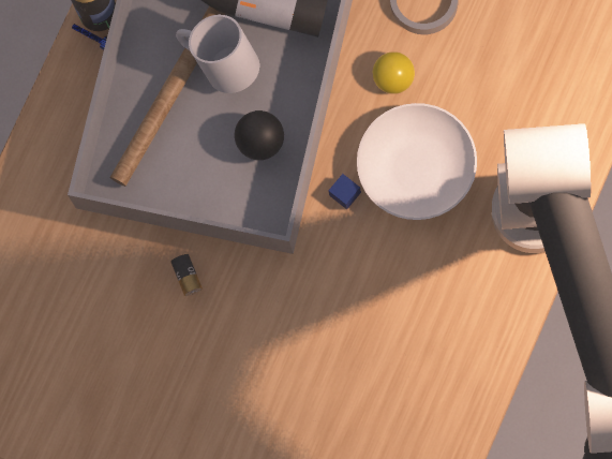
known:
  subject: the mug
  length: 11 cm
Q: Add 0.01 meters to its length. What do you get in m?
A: 0.12 meters.
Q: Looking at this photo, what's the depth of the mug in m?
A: 3.73 meters.
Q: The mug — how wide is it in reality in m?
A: 0.08 meters.
